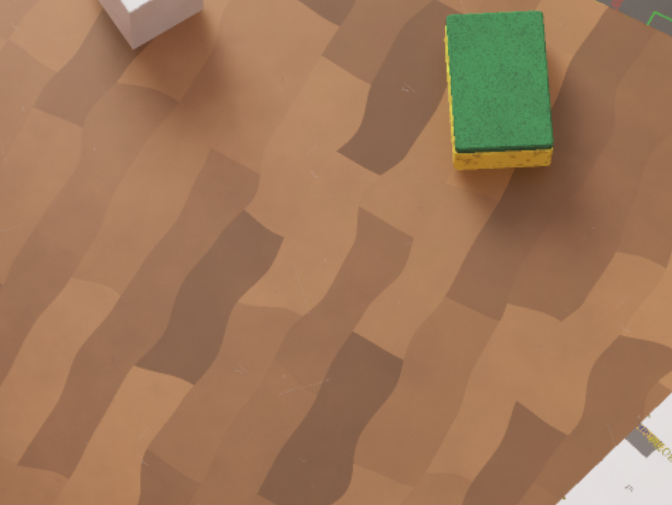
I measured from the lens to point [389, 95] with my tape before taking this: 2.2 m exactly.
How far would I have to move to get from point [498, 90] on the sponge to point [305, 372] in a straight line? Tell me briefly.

0.19 m

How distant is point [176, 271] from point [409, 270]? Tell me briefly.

Straight line: 0.13 m.

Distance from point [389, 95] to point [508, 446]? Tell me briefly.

Straight line: 0.22 m.

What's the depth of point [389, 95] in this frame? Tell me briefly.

The depth is 2.2 m.

